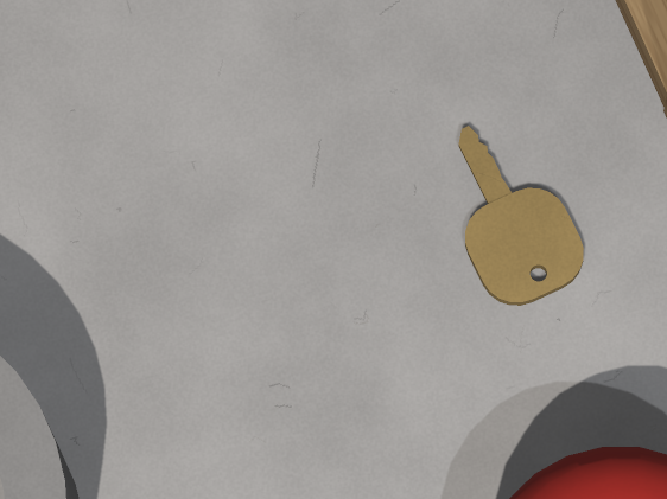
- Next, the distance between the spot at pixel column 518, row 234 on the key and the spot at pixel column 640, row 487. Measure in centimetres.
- 9cm.
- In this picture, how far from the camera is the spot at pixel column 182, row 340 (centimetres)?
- 84.7cm.
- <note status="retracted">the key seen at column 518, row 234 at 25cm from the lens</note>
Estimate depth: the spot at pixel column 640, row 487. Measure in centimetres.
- 78cm.
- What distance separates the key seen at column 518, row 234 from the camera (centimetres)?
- 84.8cm.
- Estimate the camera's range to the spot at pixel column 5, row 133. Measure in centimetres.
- 86.1cm.
